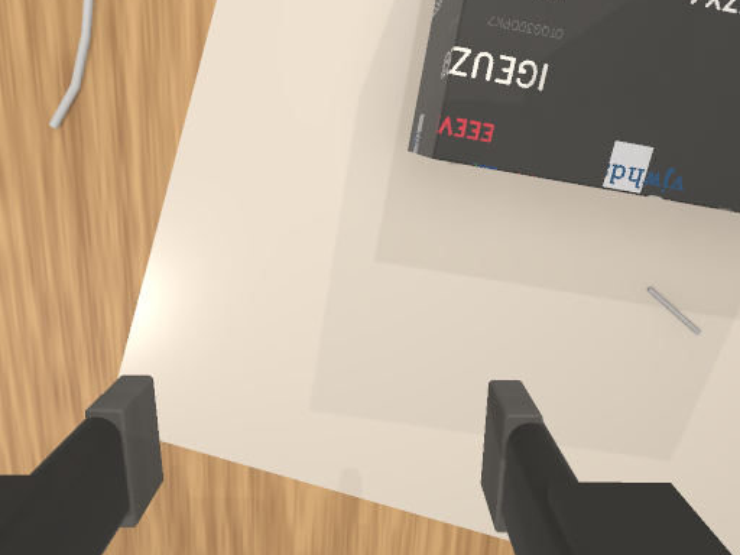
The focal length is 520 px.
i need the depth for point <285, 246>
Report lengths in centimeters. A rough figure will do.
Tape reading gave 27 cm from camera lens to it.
27

